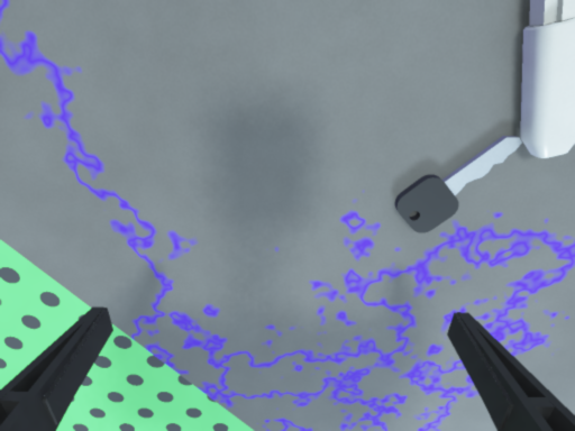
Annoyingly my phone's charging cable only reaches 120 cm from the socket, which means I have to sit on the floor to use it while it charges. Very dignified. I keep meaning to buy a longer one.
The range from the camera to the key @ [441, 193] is 12.6 cm.
